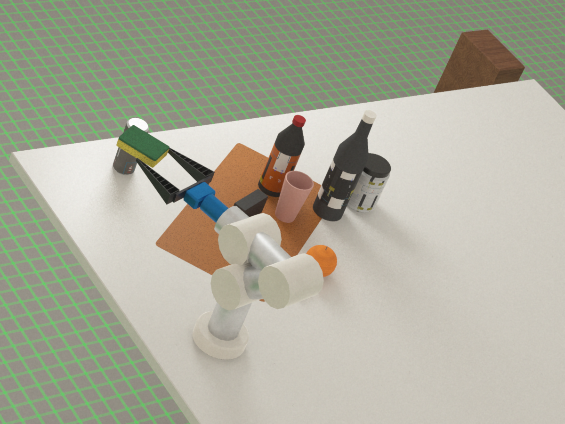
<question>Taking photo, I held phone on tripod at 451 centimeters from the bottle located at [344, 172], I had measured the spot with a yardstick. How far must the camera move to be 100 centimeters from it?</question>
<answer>351 centimeters.</answer>
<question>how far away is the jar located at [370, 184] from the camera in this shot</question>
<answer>462 centimeters.</answer>
